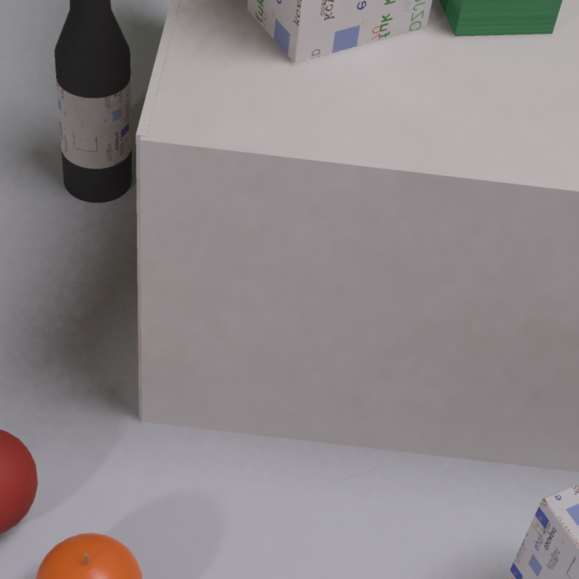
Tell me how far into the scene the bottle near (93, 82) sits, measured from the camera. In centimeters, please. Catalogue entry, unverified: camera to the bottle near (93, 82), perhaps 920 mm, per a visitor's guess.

90.8 cm

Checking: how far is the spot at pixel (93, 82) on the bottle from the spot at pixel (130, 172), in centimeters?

11.8 cm

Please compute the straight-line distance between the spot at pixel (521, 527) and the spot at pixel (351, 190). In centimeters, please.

30.1 cm

